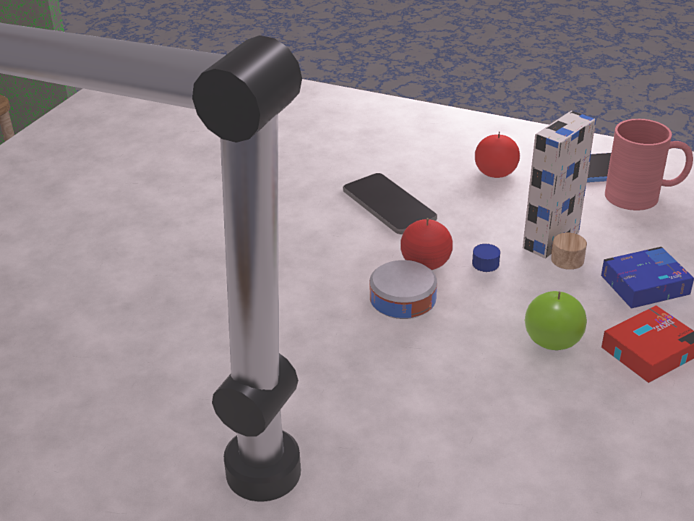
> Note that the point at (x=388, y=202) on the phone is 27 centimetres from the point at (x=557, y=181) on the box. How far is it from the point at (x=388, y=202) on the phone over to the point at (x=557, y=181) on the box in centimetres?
27 centimetres
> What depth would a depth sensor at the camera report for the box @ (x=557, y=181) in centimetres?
126.2 centimetres
